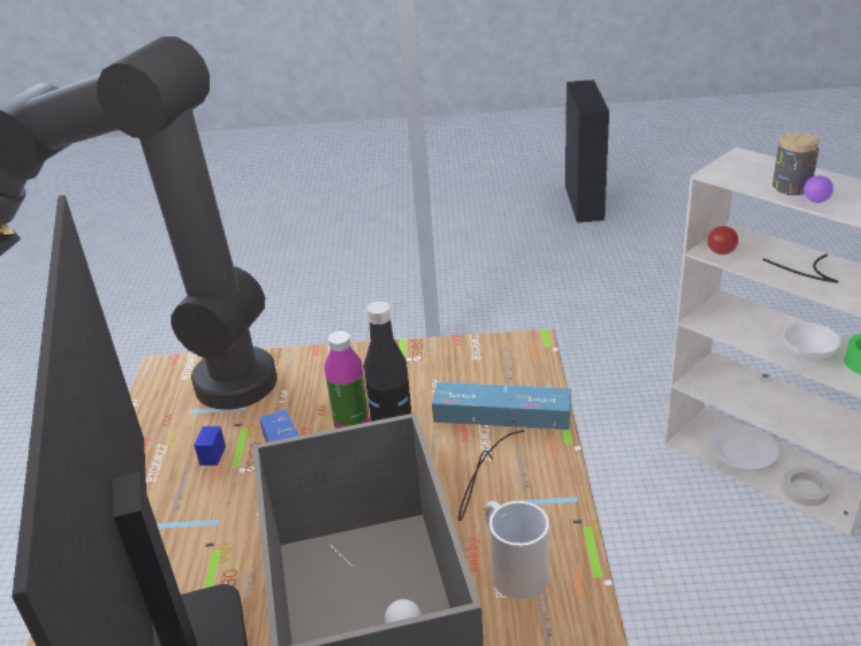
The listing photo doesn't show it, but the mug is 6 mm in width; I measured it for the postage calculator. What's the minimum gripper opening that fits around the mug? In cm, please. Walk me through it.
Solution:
6 mm can't be right, so I'll go by the picture.
Depth ≈ 104.8 cm
Edge pixels: (491, 550), (548, 550)
Size in the image = 548 − 491 = 57 px
Focal length ≈ 910 px
Actual size = depth × size in the image / focal length = 104.8 × 57 / 910 = 6.6 cm
